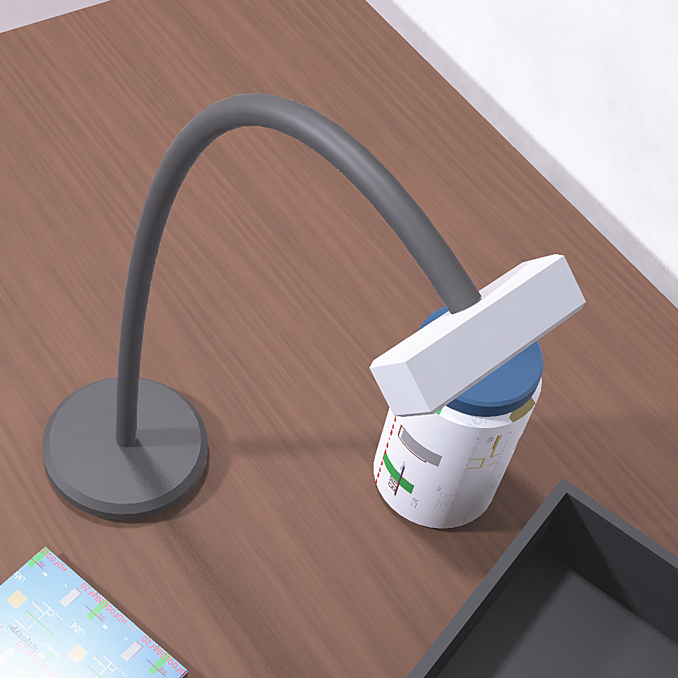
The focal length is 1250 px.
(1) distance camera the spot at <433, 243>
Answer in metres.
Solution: approx. 0.483 metres
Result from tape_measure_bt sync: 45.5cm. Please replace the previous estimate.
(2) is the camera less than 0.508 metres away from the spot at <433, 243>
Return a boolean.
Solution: true
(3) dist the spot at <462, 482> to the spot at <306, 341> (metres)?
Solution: approx. 0.187 metres
